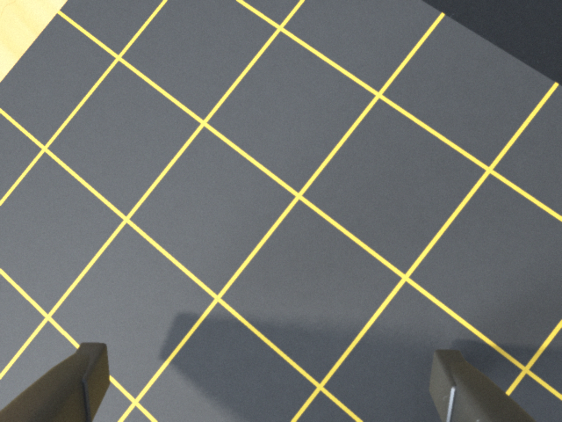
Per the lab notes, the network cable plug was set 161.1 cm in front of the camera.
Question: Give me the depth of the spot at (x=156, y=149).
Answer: 16.3 cm or so.

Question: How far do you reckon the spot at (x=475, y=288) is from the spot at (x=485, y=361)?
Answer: About 1.9 cm.

